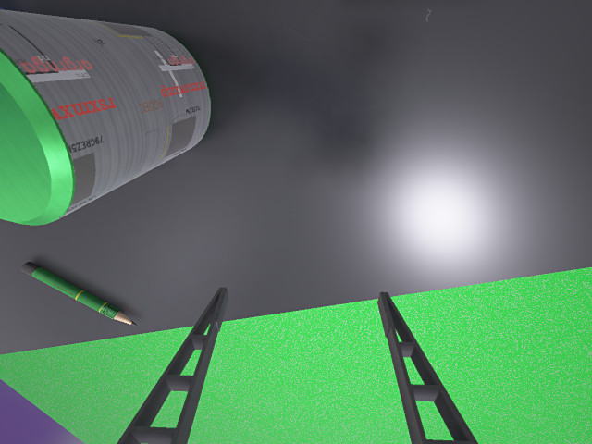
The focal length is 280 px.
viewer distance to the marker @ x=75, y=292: 312 mm.
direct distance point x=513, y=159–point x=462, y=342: 1646 mm.
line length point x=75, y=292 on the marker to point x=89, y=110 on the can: 295 mm.
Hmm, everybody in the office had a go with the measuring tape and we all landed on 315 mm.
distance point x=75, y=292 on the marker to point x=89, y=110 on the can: 315 mm.
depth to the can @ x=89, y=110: 107 mm.
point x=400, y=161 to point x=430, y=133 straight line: 24 mm.
